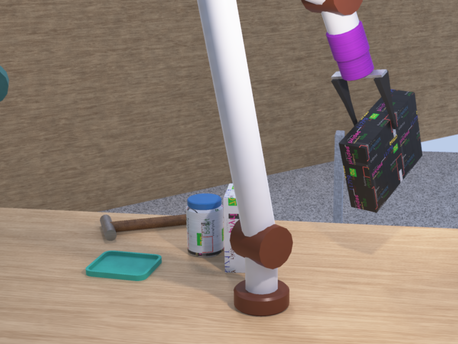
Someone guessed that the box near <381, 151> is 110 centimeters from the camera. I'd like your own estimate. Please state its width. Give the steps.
Depth ≈ 159.4 cm
Edges: (347, 190), (416, 104)
Size in the image = √((416 - 347)² + (190 - 104)²) = 110 px
Focal length ≈ 810 px
True size = depth × size in the image / focal length = 159.4 × 110 / 810 = 21.6 cm
